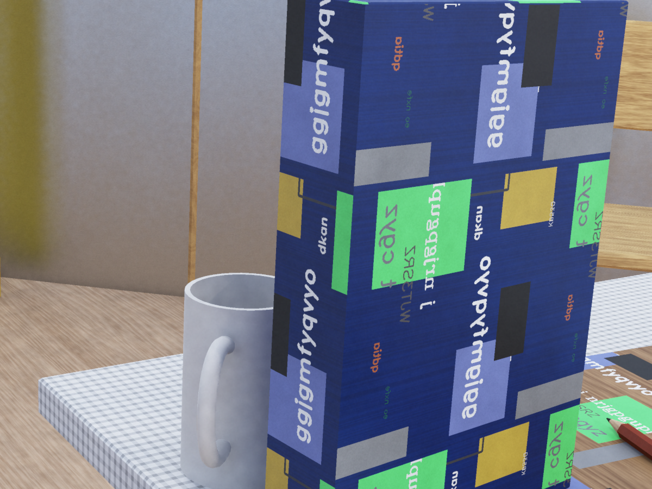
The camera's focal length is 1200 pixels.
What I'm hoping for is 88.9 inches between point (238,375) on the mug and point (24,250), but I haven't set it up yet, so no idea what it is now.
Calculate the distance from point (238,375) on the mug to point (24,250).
108.8 inches
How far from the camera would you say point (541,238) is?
24.6 inches
